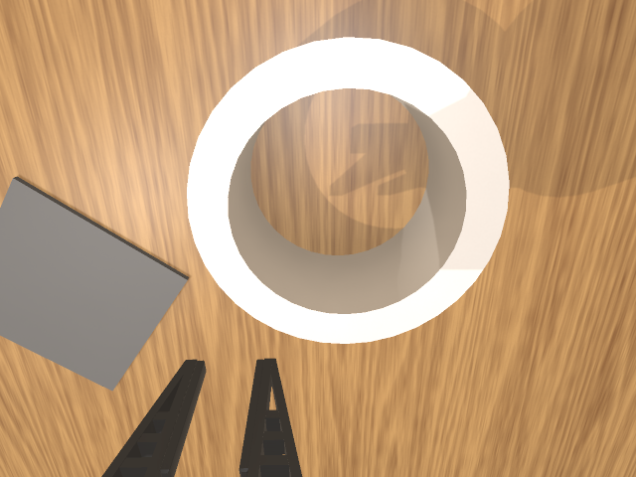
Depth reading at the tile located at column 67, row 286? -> The camera is 7.6 inches from the tile located at column 67, row 286.
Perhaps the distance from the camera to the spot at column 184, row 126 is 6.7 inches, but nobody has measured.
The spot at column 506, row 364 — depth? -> Roughly 8.5 inches.
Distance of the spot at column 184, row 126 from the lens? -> It's roughly 6.6 inches from the lens.
